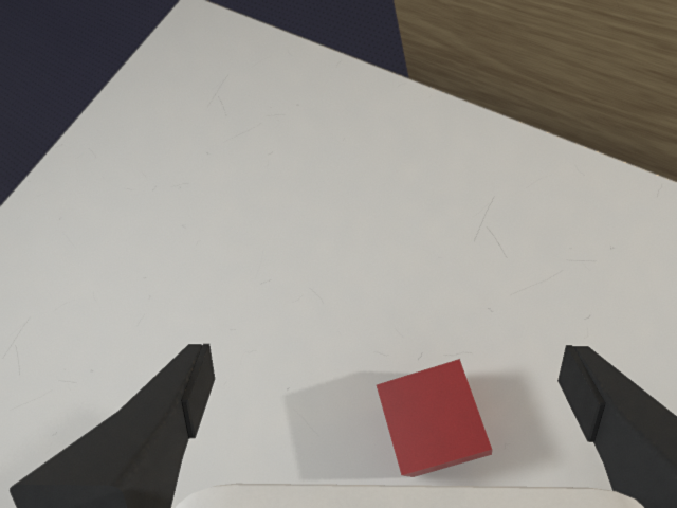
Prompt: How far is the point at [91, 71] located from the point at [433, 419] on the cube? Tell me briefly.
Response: Roughly 64.7 in in a straight line.

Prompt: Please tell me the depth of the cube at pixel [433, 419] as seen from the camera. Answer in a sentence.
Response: The cube at pixel [433, 419] sits about 10.9 in away.

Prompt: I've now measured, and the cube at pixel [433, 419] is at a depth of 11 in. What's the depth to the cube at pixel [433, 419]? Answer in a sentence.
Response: It's 11 in, as stated.

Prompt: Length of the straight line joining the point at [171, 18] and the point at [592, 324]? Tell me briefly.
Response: Straight line: 18 in.

